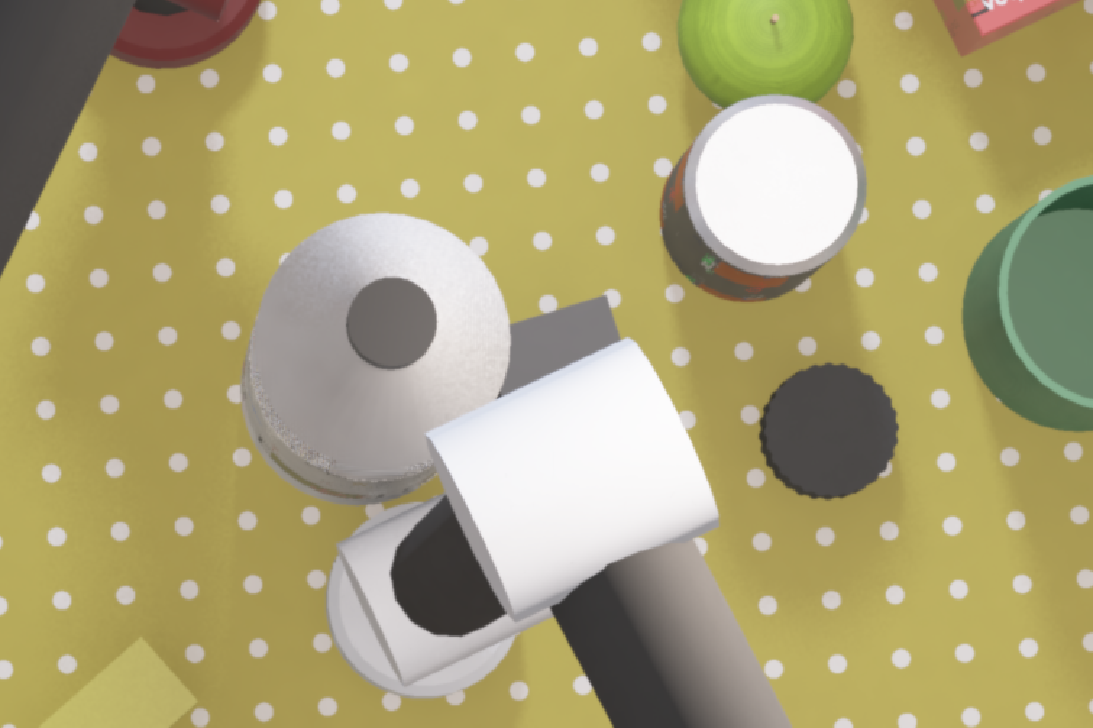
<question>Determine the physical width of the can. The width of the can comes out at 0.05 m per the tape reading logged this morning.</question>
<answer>0.05 m</answer>
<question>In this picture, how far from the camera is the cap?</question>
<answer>2.09 m</answer>
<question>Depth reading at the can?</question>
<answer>2.02 m</answer>
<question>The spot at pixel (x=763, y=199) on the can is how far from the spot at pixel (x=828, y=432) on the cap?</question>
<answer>0.1 m</answer>
